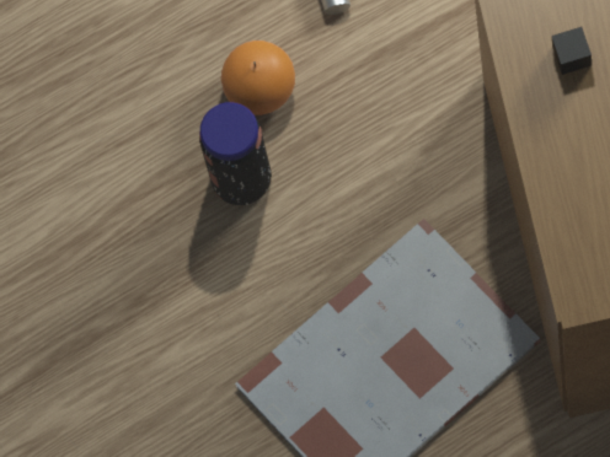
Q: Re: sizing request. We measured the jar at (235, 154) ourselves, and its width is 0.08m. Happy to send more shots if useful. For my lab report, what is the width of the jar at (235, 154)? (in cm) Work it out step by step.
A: Physical span = 8.0 cm, as given
Answer: 8.0 cm
